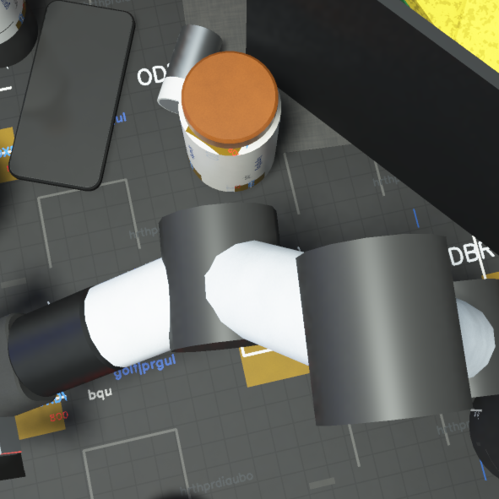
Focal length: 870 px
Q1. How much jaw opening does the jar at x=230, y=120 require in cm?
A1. 6.3cm

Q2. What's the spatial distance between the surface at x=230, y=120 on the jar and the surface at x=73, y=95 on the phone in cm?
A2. 17.6cm

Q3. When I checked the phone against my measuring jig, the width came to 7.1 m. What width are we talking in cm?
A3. That 7.1 m doesn't fit this picture. I'd estimate 7.1cm.

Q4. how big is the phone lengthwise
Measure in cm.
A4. 14.6cm

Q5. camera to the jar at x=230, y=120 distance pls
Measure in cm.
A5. 53.9cm

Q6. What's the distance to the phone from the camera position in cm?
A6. 65.9cm

